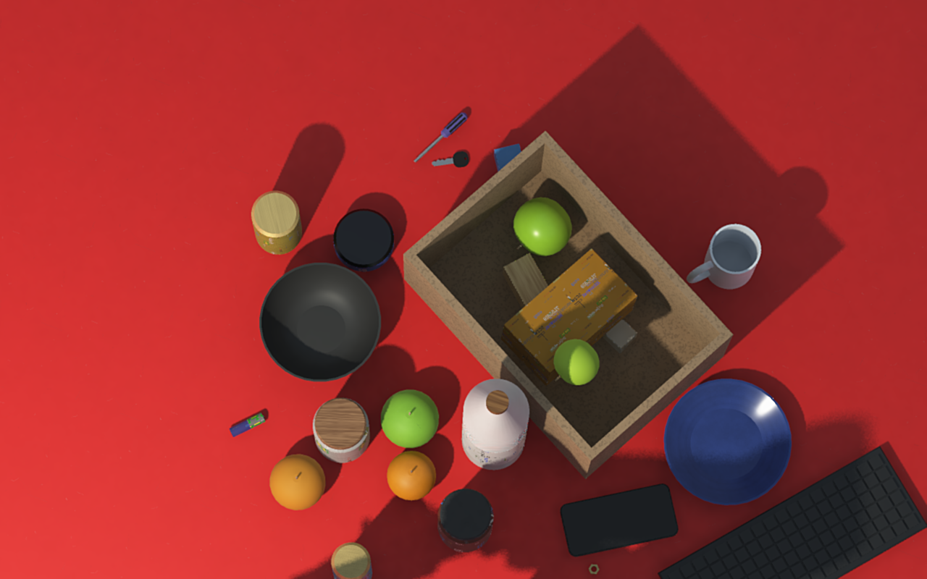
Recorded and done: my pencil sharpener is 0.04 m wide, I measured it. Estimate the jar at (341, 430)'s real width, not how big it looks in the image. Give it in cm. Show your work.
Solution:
Depth ≈ 488.6 cm
Endpoints: (314, 433), (369, 426)
Size in pixels = √((369 - 314)² + (433 - 426)²) = 55 px
Focal length ≈ 3590 px
Actual size = depth · size in pixels / focal length = 488.6 · 55 / 3590 = 7.5 cm
